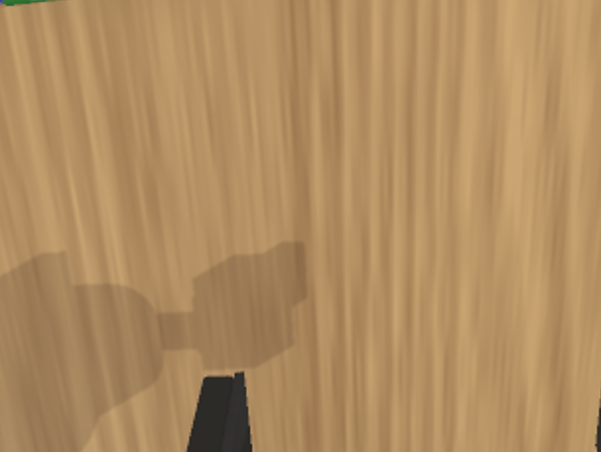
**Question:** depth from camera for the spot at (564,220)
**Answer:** 25.6 cm.

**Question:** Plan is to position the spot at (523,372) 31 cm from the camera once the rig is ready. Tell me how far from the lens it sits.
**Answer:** 28.5 cm.

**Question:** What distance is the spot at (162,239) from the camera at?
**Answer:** 25.9 cm.

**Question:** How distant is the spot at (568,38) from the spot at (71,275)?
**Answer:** 16.1 cm.

